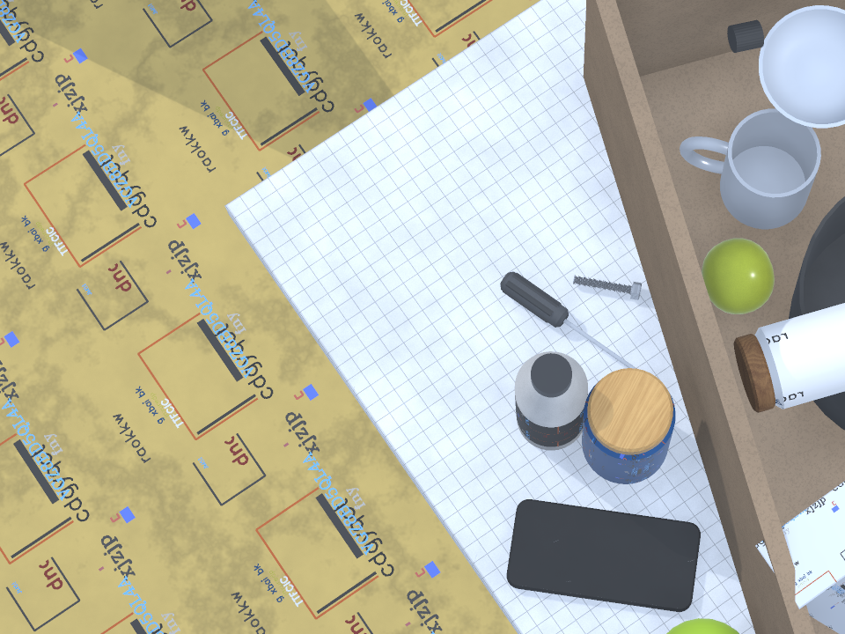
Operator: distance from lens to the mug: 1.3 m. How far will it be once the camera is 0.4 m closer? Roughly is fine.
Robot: 0.9 m
